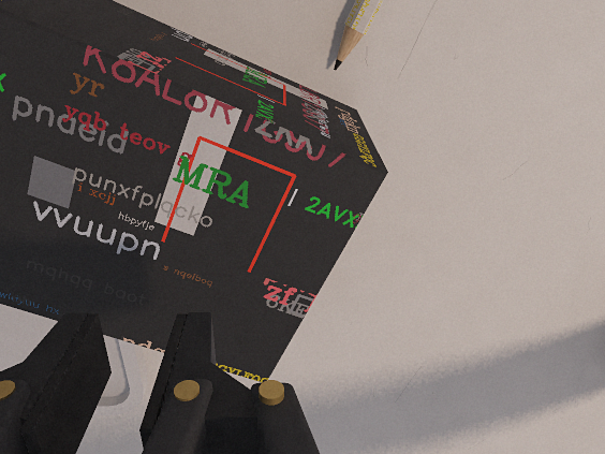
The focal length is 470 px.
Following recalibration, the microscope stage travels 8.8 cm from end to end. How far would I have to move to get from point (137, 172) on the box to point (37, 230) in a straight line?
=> About 3.9 cm
